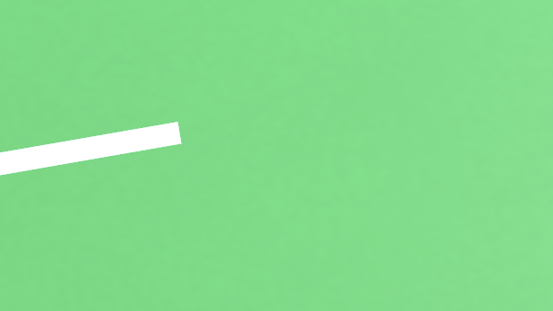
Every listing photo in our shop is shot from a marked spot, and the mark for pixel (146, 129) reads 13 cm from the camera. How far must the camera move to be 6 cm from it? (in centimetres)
7 cm.
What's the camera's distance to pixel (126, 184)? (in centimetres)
12.8 cm.
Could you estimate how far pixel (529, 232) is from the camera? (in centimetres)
12.4 cm.
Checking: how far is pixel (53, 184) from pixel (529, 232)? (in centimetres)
3.2 cm.
